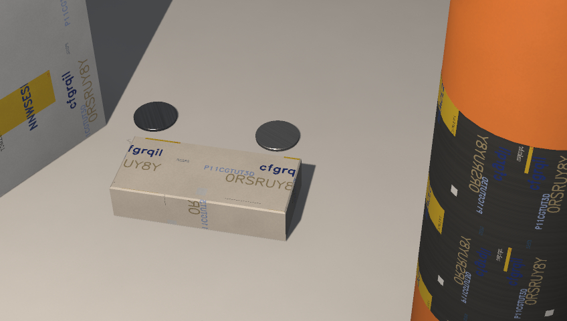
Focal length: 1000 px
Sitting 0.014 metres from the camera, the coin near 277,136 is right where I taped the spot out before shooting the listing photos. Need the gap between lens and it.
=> That 0.014 metres doesn't fit this picture. I'd estimate 0.566 metres.
